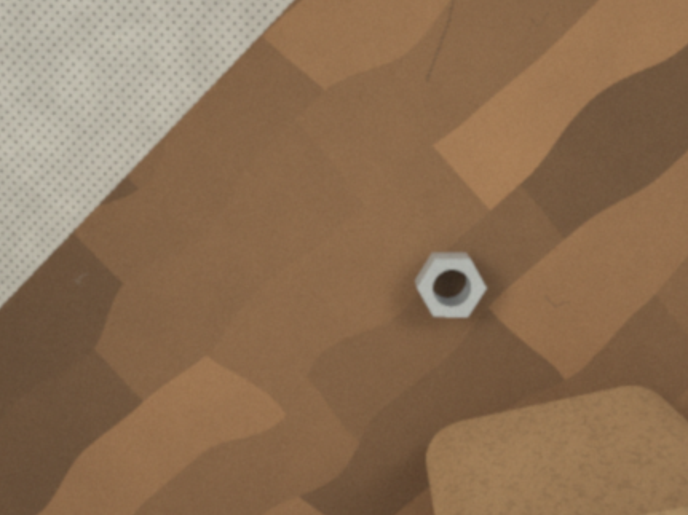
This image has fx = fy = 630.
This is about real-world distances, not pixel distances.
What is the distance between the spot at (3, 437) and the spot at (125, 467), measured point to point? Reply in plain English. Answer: Estimated: 4.5 cm.
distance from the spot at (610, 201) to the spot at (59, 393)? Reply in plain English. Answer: Somewhere around 20 cm.
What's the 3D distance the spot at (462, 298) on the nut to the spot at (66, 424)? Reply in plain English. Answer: Roughly 14.8 cm.
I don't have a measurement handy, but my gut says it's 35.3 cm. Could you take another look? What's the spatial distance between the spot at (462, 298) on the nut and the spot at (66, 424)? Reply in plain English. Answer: Looks like 14.8 cm.
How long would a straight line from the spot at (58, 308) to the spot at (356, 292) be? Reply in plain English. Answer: roughly 10.3 cm
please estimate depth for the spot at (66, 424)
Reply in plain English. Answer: Depth: 22.7 cm.
